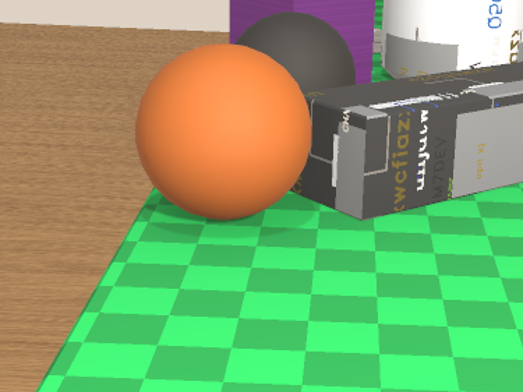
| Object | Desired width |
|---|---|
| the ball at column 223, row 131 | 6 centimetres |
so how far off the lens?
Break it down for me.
True size ~ 5.9 cm
Edges: (161, 69), (285, 193)
Size in pixels = sqrt((285 - 161)**2 + (193 - 69)**2) = 175 px
Focal length ~ 1150 px
Distance = focal length * true size / size in pixels = 1150 * 5.9 / 175 = 38.8 cm
